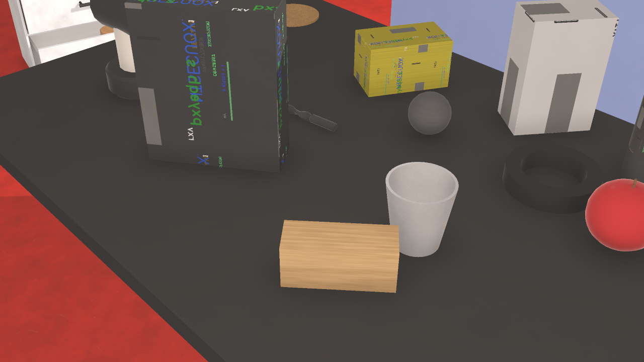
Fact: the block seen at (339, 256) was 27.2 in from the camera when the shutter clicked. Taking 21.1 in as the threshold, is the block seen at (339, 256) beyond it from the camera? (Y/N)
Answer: Y
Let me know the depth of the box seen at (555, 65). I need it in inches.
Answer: That's 35.4 in.
